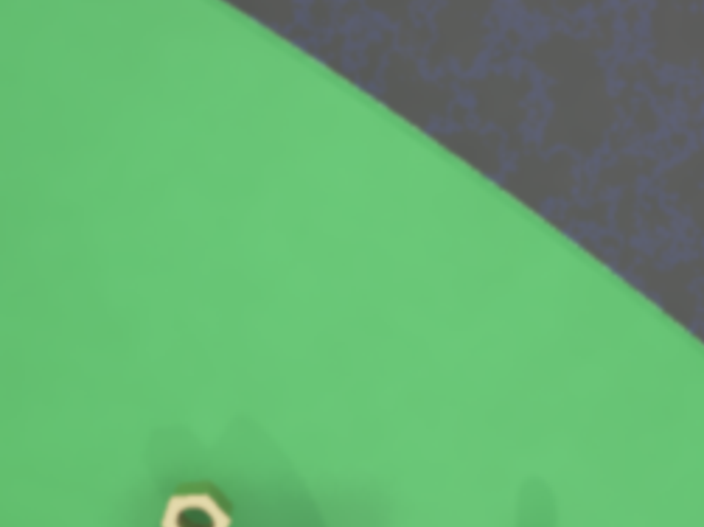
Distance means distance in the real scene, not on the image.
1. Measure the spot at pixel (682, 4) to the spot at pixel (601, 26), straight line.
10.1 centimetres
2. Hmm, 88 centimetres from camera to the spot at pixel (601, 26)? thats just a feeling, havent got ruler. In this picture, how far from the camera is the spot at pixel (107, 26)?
Roughly 18.4 centimetres from the viewpoint.
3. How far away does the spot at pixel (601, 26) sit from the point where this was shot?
Maybe 84.5 centimetres.
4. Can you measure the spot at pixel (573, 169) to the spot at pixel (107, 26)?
They're about 76.2 centimetres apart.
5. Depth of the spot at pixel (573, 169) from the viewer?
The spot at pixel (573, 169) sits about 88.2 centimetres away.
